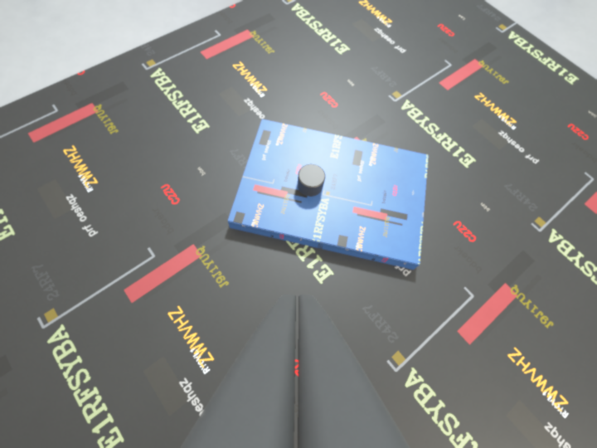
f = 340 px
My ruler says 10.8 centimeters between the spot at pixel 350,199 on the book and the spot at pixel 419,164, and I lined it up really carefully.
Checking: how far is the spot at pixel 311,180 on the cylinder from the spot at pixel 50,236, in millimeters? 308 mm.
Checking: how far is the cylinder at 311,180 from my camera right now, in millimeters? 394 mm.
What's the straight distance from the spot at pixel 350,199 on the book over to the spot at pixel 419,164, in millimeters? 108 mm.
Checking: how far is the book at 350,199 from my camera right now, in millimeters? 414 mm.
